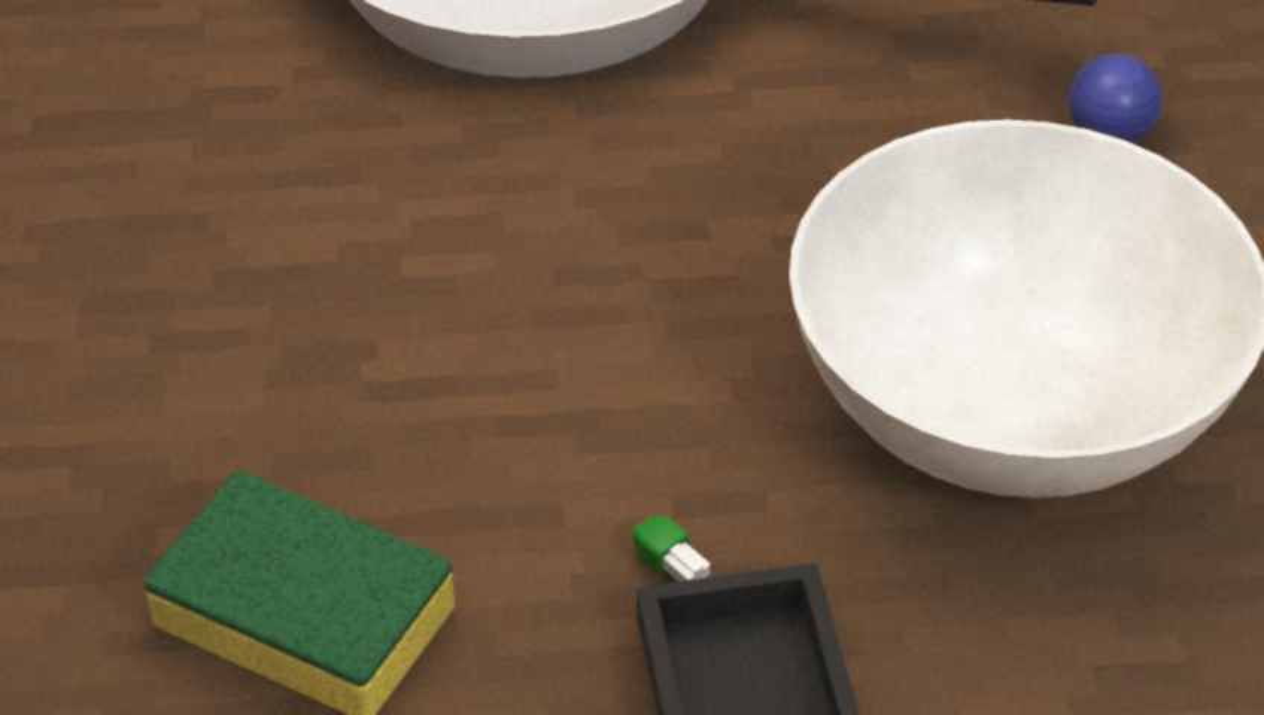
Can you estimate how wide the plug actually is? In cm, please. about 2 centimeters
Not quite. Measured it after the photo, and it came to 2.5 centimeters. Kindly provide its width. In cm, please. 2.5 centimeters
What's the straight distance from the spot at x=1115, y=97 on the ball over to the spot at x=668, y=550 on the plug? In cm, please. about 40.1 centimeters
